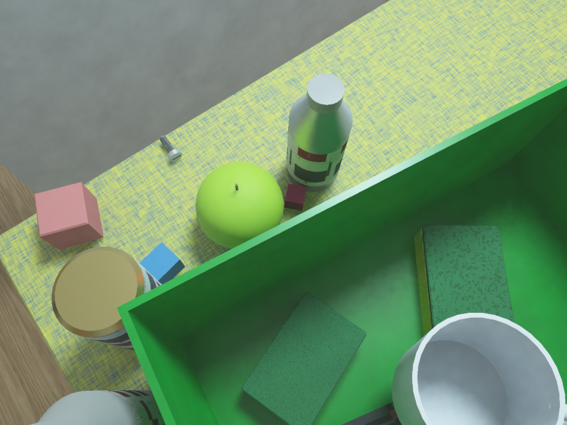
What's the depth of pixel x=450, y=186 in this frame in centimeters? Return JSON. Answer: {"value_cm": 45.8}
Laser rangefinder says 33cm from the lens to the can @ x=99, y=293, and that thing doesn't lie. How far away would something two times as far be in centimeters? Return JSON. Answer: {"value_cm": 66}
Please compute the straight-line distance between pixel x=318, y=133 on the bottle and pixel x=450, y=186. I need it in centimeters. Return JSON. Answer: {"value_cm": 15.7}
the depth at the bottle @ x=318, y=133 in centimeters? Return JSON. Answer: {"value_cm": 39.4}
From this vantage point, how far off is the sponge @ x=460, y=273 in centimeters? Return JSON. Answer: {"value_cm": 42.9}
